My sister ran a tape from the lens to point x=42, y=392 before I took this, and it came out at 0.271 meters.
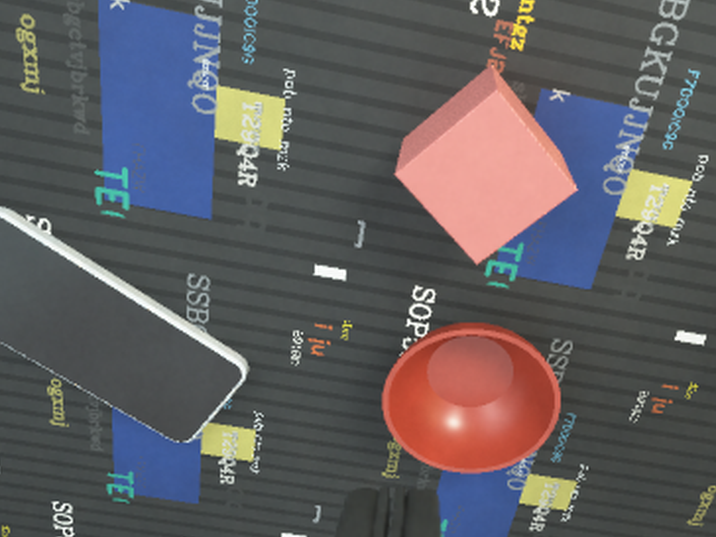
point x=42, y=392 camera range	0.271 meters.
